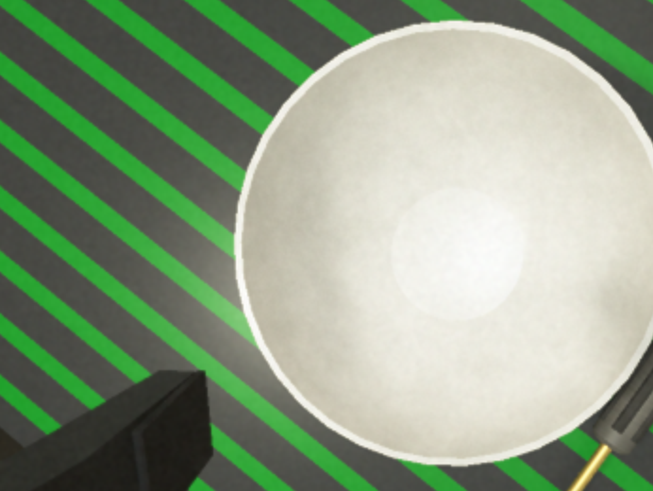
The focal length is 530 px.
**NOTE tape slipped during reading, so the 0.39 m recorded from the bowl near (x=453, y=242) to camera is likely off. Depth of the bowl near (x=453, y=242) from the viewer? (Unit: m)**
0.287

